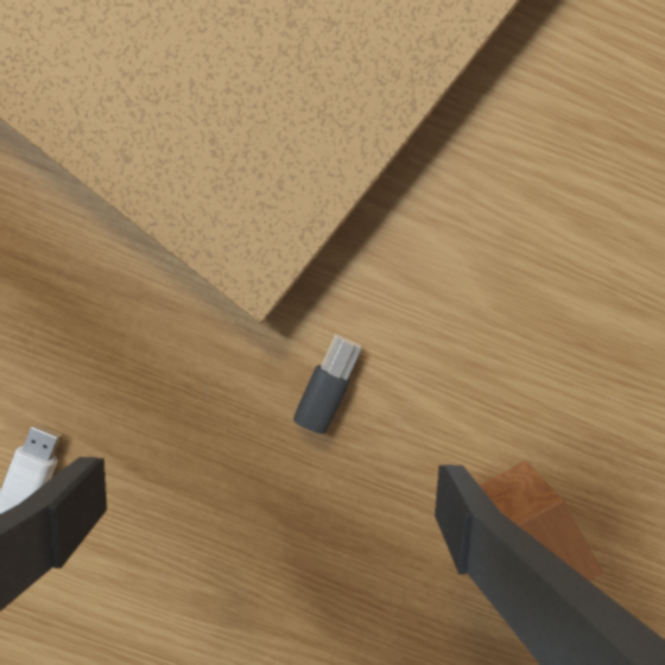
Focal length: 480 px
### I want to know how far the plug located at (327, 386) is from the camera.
About 19.6 centimetres.

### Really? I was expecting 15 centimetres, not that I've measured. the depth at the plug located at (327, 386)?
About 19.6 centimetres.

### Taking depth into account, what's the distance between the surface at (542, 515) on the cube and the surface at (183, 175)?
About 18.4 centimetres.

